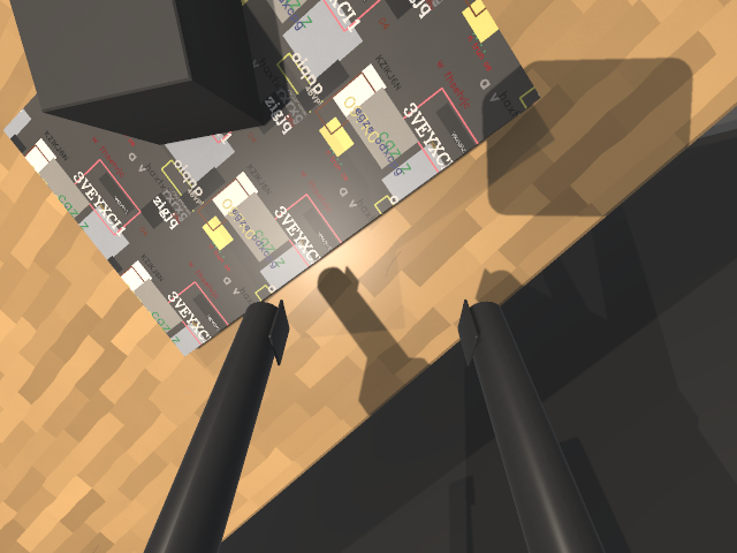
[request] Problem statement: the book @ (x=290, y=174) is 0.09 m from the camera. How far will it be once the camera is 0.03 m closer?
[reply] 0.06 m
